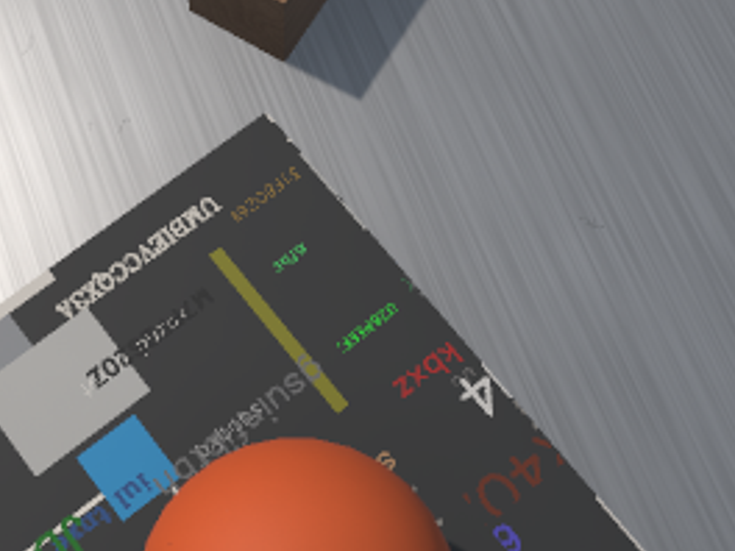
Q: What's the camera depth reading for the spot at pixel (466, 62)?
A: ~33.4 cm
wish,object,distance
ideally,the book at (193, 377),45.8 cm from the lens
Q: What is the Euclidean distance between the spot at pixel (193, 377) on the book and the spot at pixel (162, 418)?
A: ~1.3 cm
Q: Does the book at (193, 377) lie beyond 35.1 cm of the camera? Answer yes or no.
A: No
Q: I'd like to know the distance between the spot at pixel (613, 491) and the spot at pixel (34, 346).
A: ~15.3 cm
